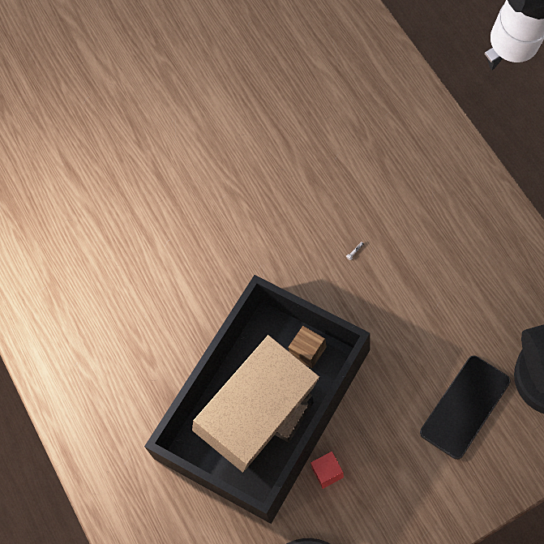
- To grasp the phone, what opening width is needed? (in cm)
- roughly 8 cm
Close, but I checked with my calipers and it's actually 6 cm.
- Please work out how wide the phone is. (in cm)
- 6 cm
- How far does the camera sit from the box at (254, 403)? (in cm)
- roughly 118 cm
